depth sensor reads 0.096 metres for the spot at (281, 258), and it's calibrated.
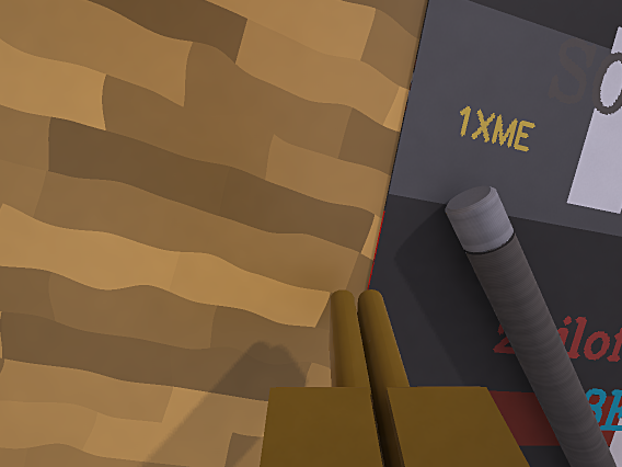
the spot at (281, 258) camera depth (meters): 0.096
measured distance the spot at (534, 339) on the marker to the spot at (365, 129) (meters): 0.077
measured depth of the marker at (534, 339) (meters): 0.102
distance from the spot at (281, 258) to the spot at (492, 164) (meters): 0.067
